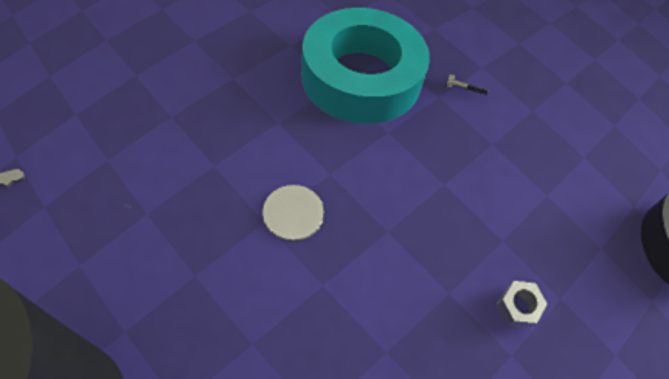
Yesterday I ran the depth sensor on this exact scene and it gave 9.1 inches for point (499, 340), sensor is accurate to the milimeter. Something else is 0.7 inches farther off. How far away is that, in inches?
That comes to 9.8 inches.
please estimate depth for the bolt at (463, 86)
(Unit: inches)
The camera is 11.9 inches from the bolt at (463, 86).
